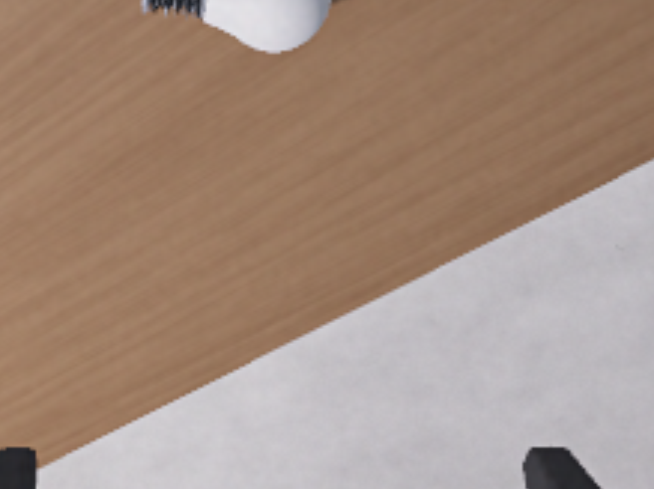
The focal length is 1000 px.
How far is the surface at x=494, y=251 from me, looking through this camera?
It's 36.9 centimeters away.
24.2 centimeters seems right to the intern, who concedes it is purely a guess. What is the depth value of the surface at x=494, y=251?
About 36.9 centimeters.
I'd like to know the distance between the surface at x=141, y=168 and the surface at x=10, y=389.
12.1 centimeters
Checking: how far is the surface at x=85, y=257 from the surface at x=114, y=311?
Around 2.8 centimeters.
